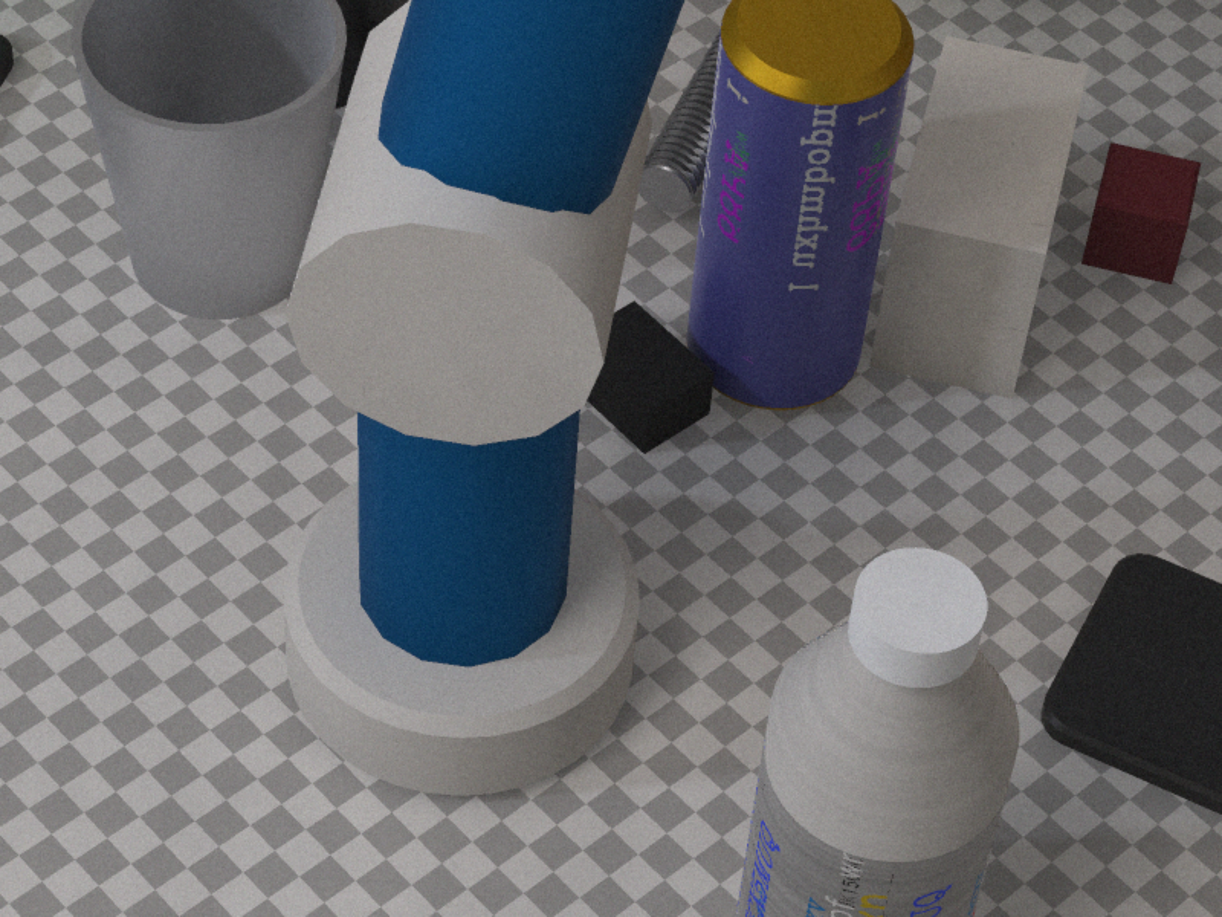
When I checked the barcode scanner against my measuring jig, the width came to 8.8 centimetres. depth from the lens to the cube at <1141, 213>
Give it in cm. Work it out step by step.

Actual size: about 2.9 cm
Opposite edges: (1095, 202), (1187, 223)
Size in pixels = sqrt((1187 - 1095)^2 + (223 - 202)^2) = 94 px
Focal length: about 3160 px
Depth = focal length * actual size / size in pixels = 3160 * 2.9 / 94 = 97.5 cm
